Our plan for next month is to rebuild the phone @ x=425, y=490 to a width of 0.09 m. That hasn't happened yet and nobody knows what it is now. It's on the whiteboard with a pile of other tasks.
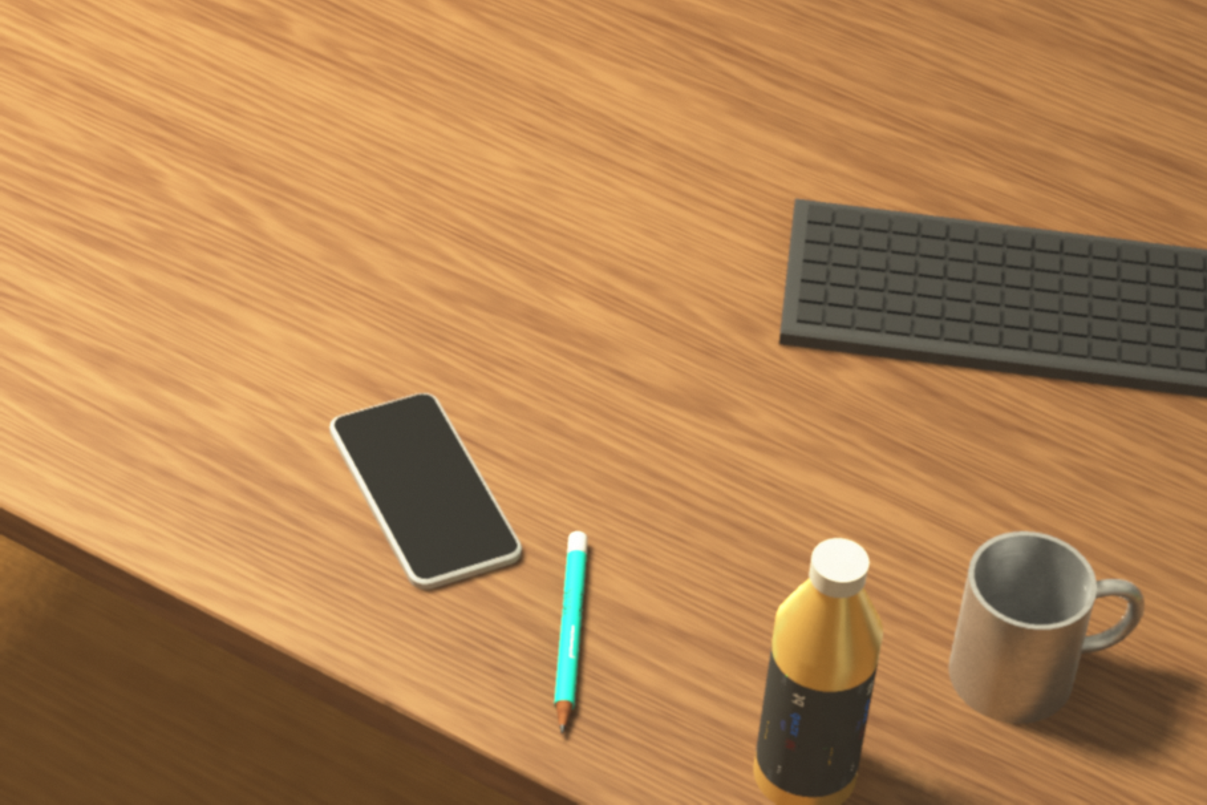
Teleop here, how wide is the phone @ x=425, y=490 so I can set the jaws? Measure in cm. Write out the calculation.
Depth: about 190.6 cm
Opposite edges: (374, 517), (473, 464)
Size in pixels = sqrt((473 - 374)^2 + (517 - 464)^2) = 112 px
Focal length: about 3160 px
Physical size = depth * size in pixels / focal length = 190.6 * 112 / 3160 = 6.8 cm
